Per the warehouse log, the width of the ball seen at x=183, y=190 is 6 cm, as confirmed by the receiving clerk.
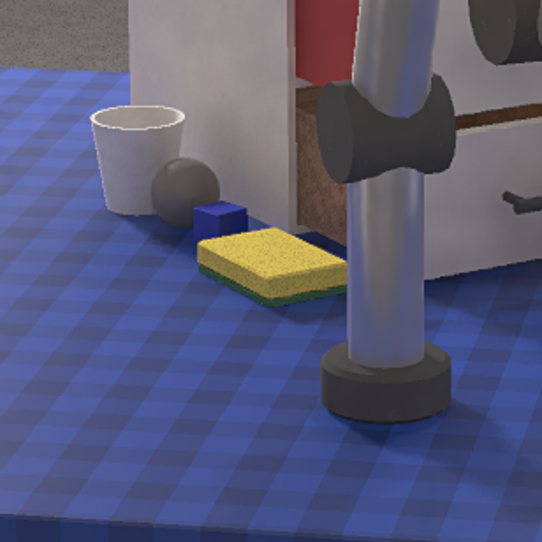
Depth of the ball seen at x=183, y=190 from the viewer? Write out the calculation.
Physical size ≈ 6.0 cm (your figure)
Opposite edges: (158, 215), (207, 166)
Size in the image = √((207 - 158)² + (215 - 166)²) = 69 px
Focal length ≈ 3180 px
Depth = focal length × physical size / size in the image = 3180 × 6.0 / 69 = 276.5 cm
